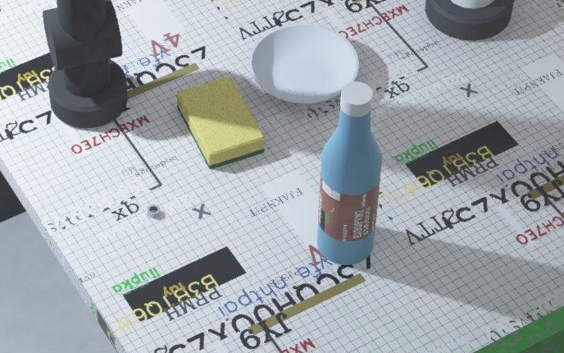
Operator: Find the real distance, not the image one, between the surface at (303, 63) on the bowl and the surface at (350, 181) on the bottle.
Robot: 0.3 m.
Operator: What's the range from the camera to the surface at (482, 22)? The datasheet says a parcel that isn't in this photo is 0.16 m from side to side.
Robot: 2 m.
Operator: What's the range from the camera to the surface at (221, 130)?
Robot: 1.9 m.
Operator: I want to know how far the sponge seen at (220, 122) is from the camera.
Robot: 1.9 m.
